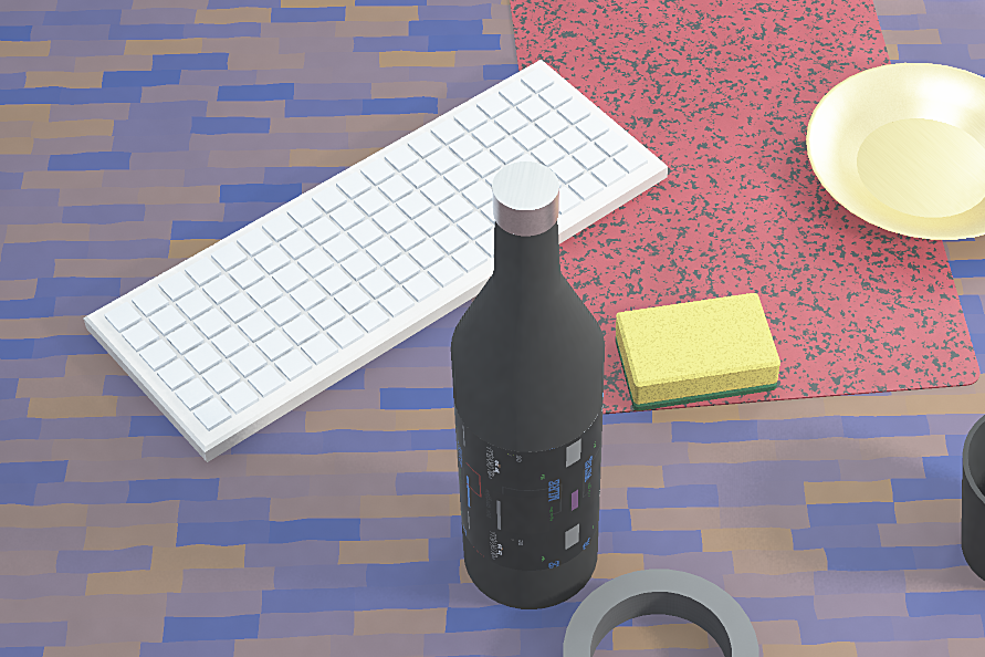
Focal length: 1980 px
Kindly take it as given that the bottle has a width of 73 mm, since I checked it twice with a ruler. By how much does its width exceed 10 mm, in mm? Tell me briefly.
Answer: That comes to 63 mm.
